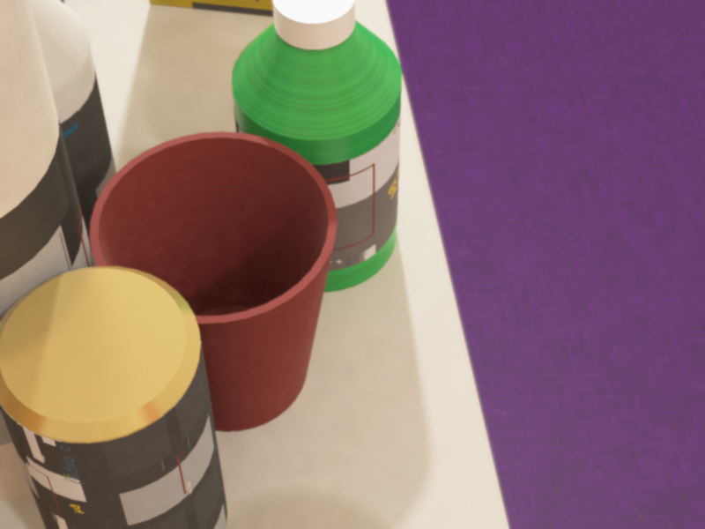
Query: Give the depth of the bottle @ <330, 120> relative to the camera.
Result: 0.52 m
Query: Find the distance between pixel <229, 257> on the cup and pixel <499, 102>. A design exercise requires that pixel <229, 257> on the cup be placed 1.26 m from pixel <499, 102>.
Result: 1.21 m
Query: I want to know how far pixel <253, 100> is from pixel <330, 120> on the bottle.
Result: 0.03 m
